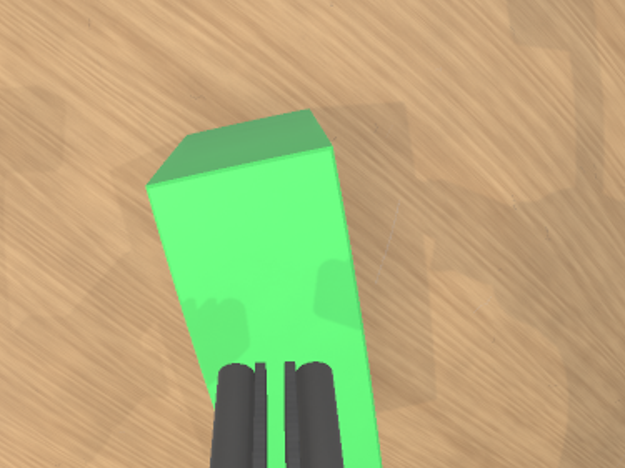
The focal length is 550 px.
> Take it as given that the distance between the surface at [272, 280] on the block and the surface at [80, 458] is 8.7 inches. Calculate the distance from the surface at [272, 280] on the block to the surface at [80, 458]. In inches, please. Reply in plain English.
I get 8.7 inches.
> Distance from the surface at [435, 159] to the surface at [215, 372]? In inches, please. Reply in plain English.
Straight line: 5.5 inches.
